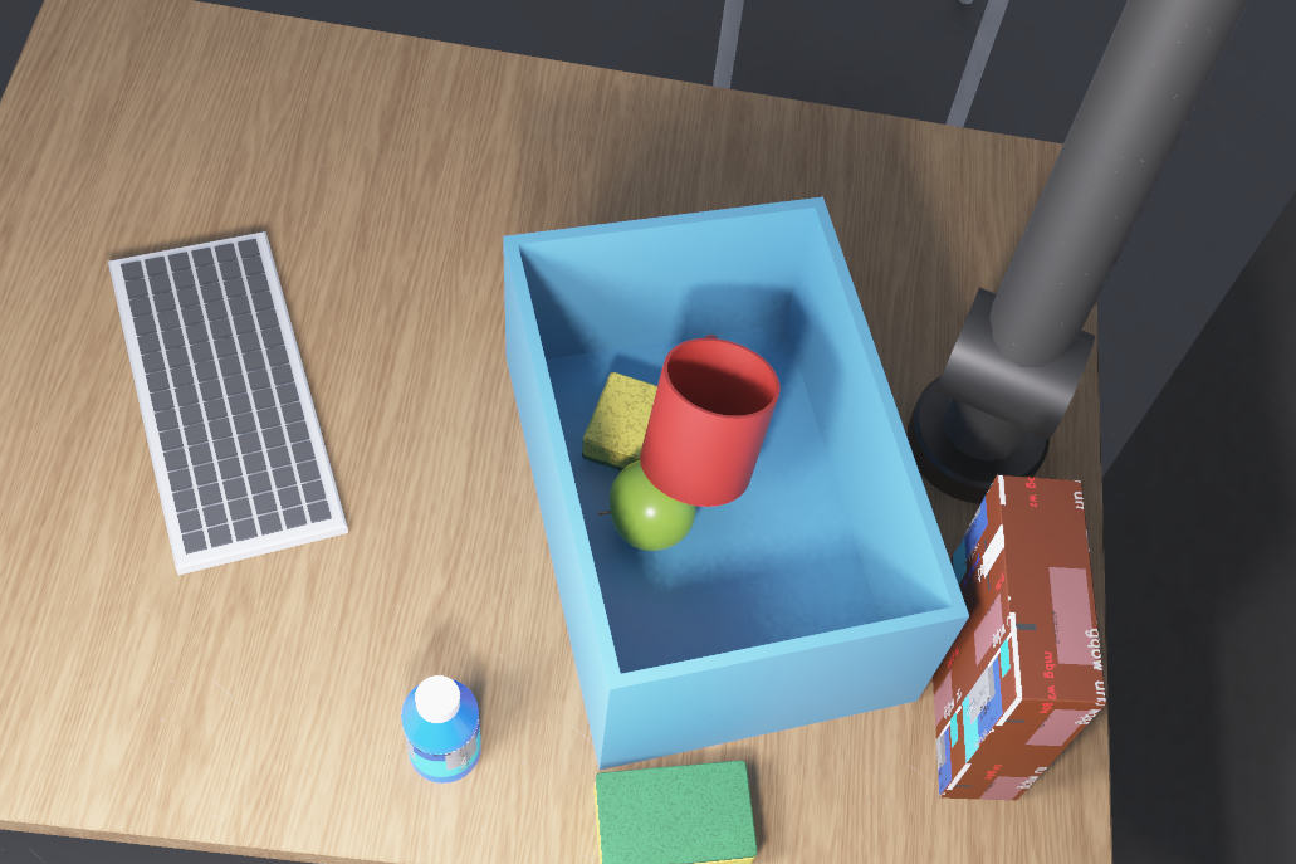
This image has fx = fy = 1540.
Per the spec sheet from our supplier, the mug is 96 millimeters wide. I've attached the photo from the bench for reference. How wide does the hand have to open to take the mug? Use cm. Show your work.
Physical size = 9.6 cm (your figure)
Answer: 9.6 cm
